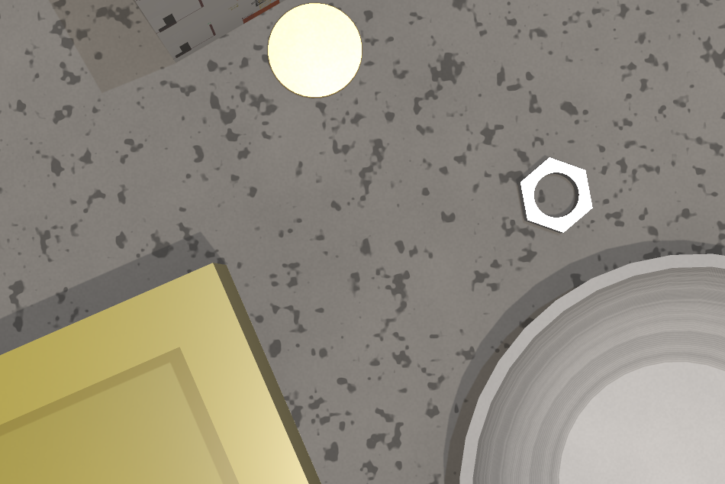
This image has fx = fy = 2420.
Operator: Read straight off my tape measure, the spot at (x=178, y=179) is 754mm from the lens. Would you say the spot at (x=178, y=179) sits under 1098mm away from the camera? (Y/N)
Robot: Y
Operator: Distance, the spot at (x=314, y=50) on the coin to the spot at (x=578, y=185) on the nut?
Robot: It comes to 92mm.
